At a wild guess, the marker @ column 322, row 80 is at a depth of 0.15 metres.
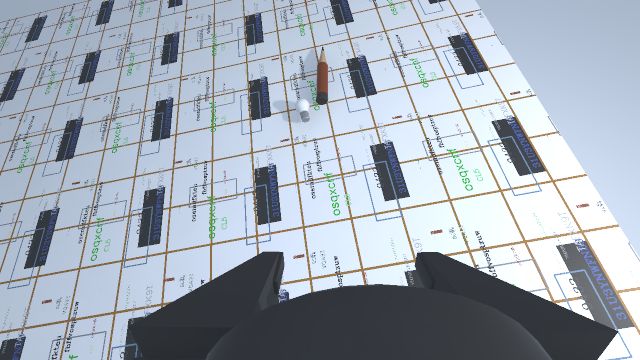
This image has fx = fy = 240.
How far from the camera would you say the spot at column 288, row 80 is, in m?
0.385 metres

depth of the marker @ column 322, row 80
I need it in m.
0.354 metres

